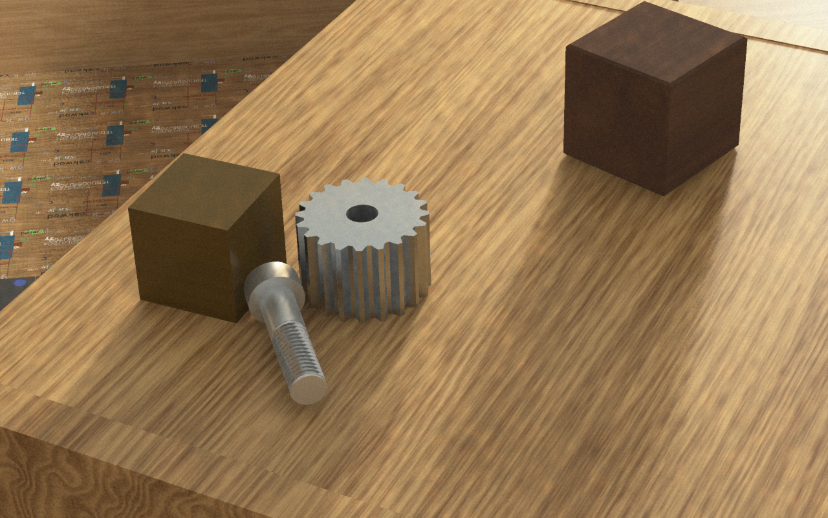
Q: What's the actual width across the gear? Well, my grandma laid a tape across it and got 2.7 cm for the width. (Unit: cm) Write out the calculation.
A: Actual size = 2.7 cm (from the question)
Answer: 2.7 cm
